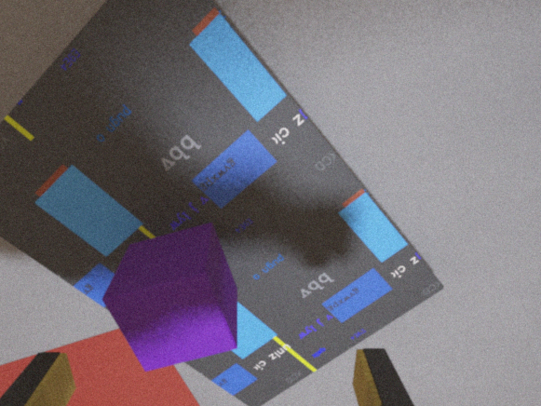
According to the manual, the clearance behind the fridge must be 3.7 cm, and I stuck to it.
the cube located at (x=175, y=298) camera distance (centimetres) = 14.9
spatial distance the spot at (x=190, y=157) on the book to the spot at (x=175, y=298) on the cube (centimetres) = 6.4
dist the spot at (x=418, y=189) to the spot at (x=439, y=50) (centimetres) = 7.1
